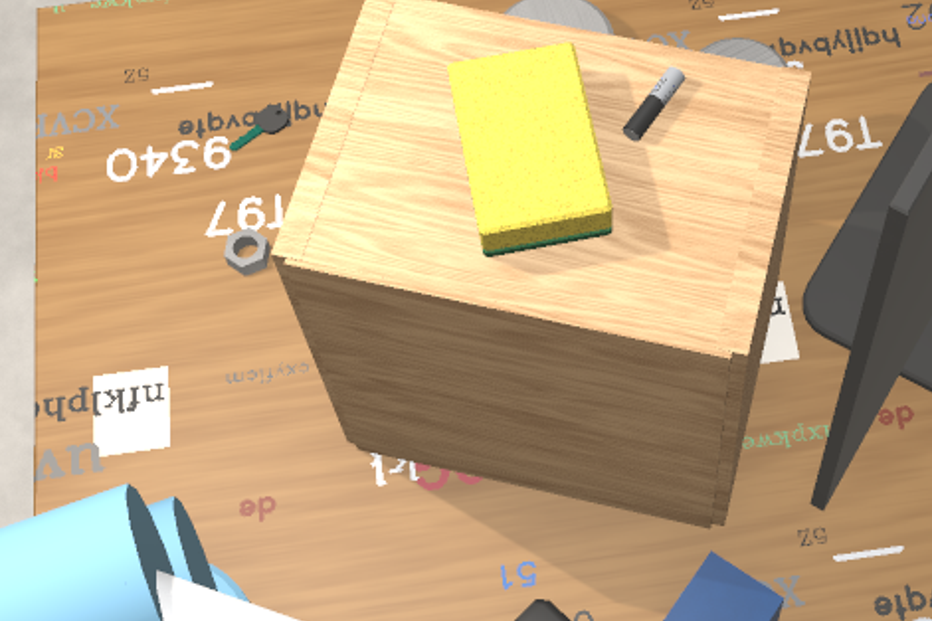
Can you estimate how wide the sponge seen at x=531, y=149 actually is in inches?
I'd say 2.6 inches.

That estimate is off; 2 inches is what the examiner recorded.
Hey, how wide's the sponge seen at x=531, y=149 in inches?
I'll go with the given 2 inches.

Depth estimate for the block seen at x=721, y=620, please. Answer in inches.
The depth is 30 inches.

